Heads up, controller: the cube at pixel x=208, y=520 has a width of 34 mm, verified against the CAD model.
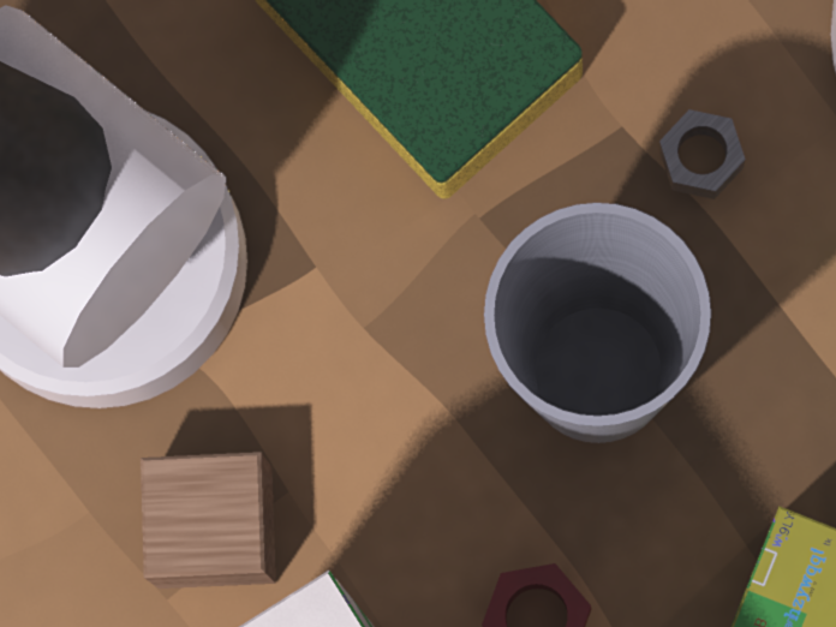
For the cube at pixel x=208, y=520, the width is 34 mm.
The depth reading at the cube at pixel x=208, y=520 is 892 mm.
